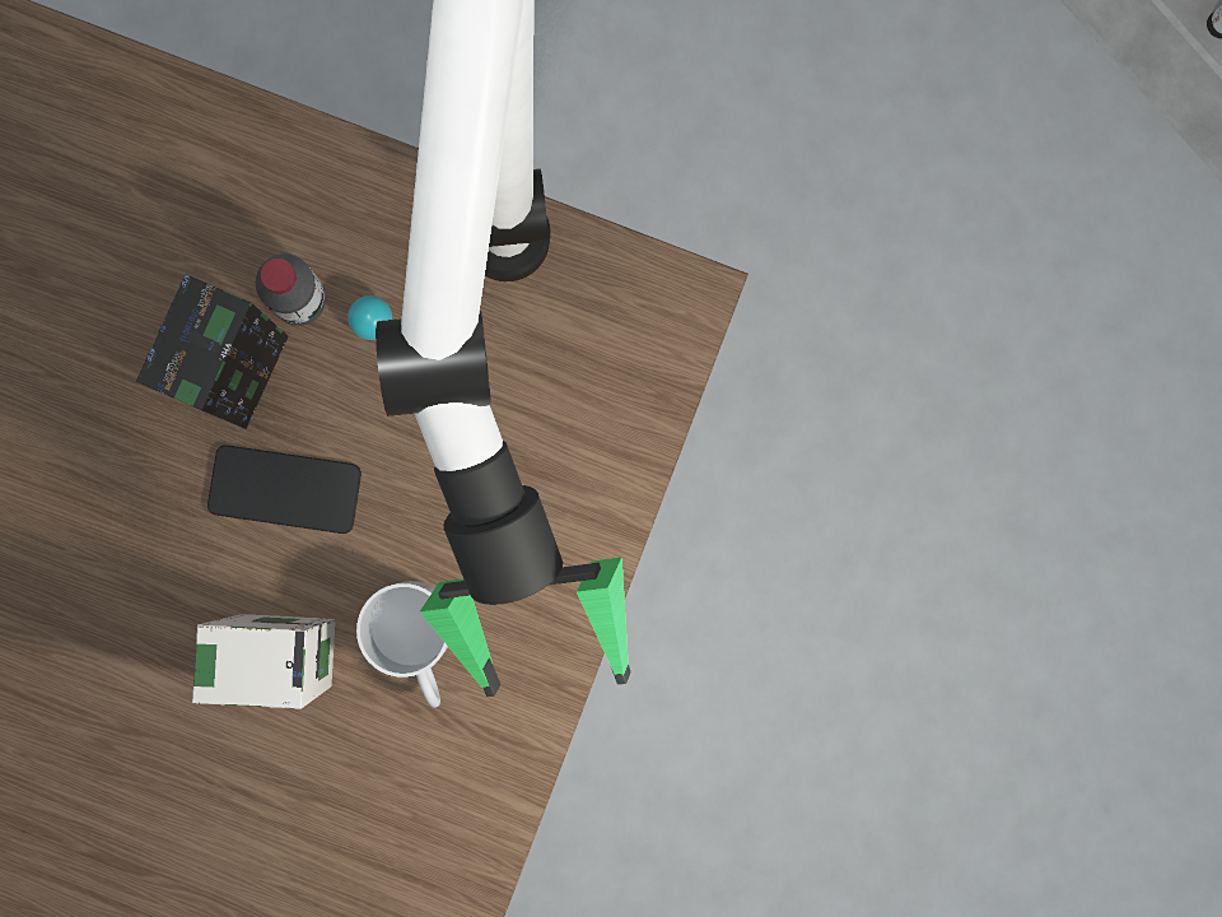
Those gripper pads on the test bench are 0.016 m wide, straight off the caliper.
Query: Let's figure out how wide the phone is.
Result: 0.068 m wide.
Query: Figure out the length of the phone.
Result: I make the phone about 0.144 m.
